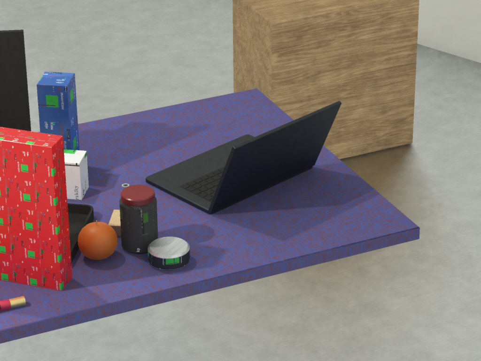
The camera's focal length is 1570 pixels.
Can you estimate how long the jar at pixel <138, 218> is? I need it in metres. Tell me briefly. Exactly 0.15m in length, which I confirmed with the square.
It's 0.15m, as stated.
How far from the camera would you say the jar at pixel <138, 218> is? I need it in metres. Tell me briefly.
3.41m.
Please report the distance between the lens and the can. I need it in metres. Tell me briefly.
Depth: 3.38m.
